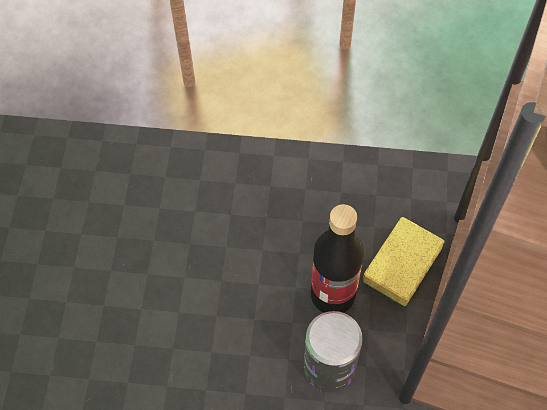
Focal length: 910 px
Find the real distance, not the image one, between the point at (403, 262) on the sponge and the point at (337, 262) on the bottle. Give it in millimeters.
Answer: Measured point to point, the point at (403, 262) on the sponge and the point at (337, 262) on the bottle are 167 millimetres apart.
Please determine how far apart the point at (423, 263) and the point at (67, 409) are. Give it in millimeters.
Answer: The 3D distance between the point at (423, 263) and the point at (67, 409) comes to 490 millimetres.
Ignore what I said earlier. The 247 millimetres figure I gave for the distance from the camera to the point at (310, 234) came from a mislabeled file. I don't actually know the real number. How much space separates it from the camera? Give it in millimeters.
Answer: The distance from the camera to the point at (310, 234) is 1249 millimetres.
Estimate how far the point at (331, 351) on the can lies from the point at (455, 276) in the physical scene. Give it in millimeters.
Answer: A string stretched from the point at (331, 351) on the can to the point at (455, 276) would measure 302 millimetres.
